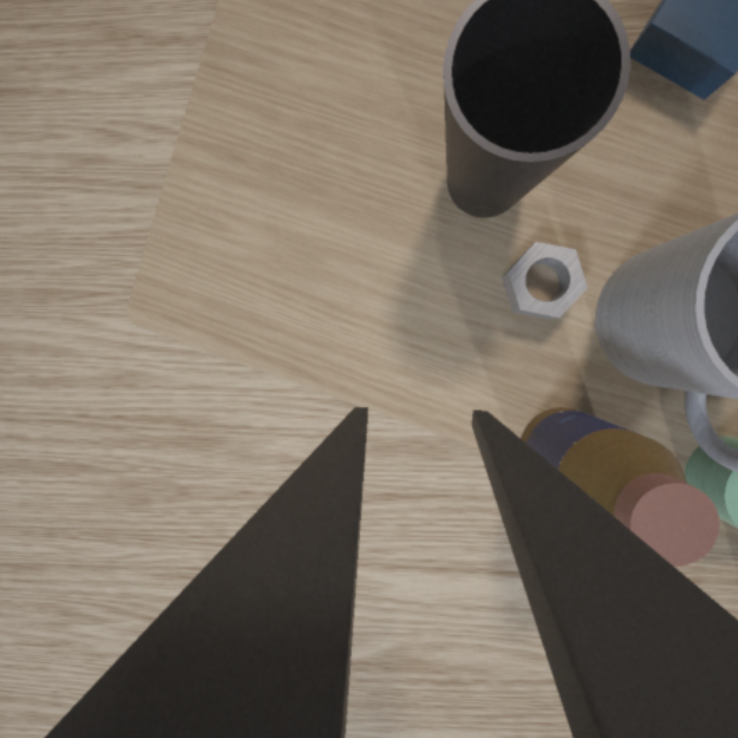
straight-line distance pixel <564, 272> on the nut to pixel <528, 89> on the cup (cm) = 9.6
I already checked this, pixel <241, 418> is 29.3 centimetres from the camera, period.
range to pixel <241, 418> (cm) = 29.3
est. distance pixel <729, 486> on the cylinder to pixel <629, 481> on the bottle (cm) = 10.8
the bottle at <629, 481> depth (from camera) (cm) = 17.2
